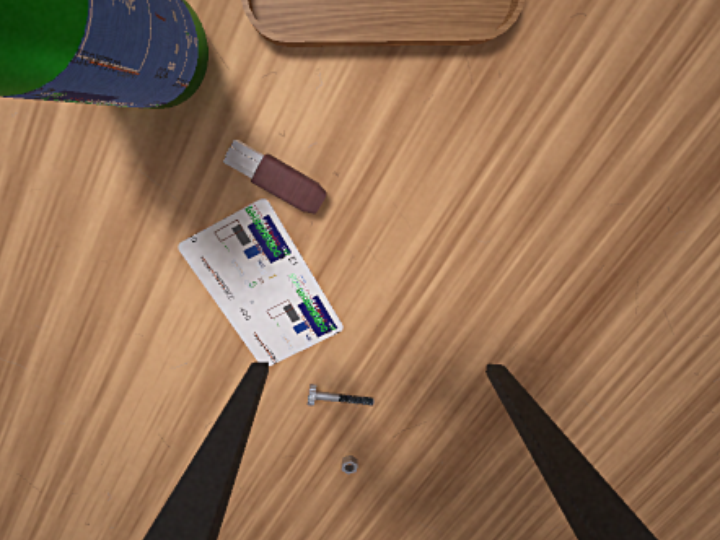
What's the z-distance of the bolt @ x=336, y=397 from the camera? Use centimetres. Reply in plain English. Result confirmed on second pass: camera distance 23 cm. Relative to the camera, the bolt @ x=336, y=397 sits at a depth of 23 cm.
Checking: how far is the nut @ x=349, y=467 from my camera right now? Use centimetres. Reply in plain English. The depth of the nut @ x=349, y=467 is 25.6 cm.
